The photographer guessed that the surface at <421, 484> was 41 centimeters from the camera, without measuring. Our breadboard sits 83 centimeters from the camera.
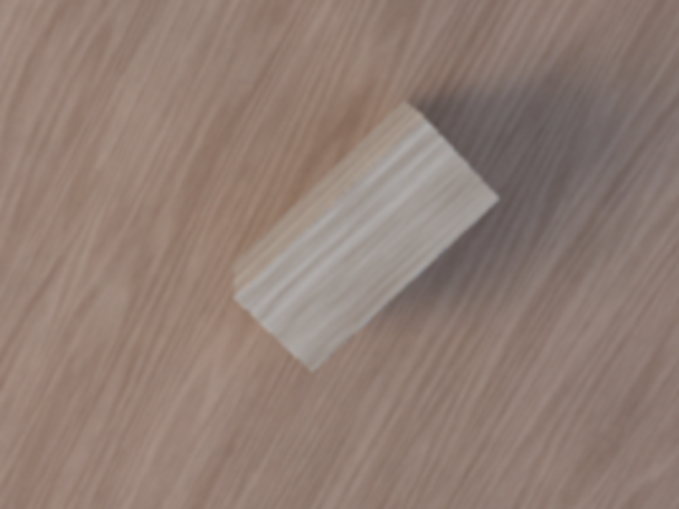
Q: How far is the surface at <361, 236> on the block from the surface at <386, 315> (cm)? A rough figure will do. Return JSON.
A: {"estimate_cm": 7}
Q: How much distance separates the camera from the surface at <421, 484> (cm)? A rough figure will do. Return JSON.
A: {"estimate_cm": 51}
